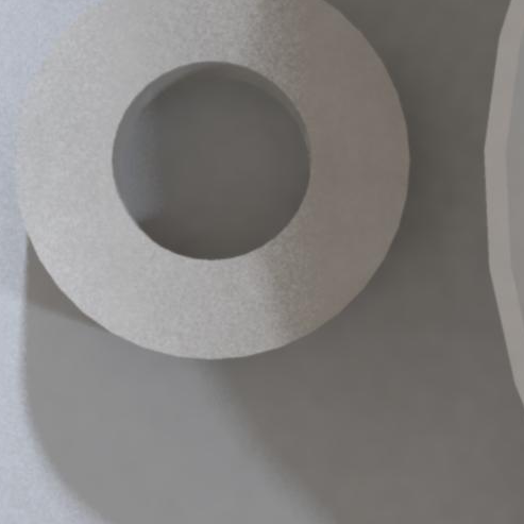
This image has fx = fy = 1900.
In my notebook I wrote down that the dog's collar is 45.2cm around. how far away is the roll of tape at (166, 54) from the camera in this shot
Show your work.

True span: about 6.3 cm
Opposite edges: (72, 301), (350, 23)
Span in the image = sqrt((350 - 72)^2 + (301 - 23)^2) = 393 px
Depth = focal length * true span / span in the image = 1900 * 6.3 / 393 = 30.5 cm
